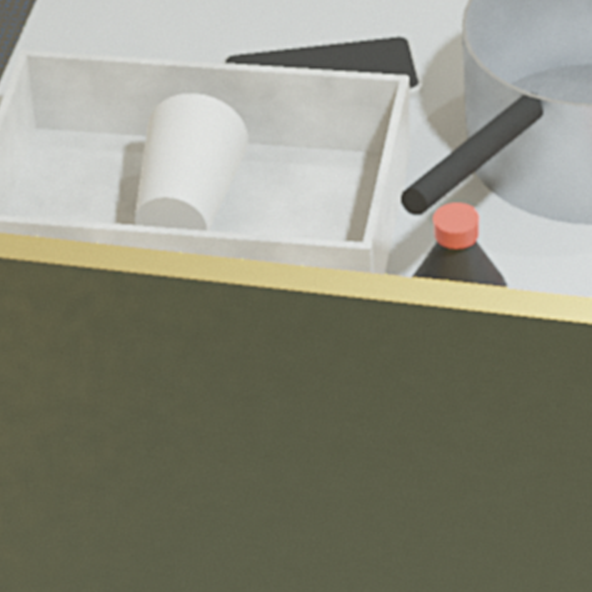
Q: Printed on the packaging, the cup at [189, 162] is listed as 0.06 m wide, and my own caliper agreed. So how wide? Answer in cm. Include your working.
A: Physical span = 6.0 cm (given)
There's nothing to calculate: the width is 6.0 cm.
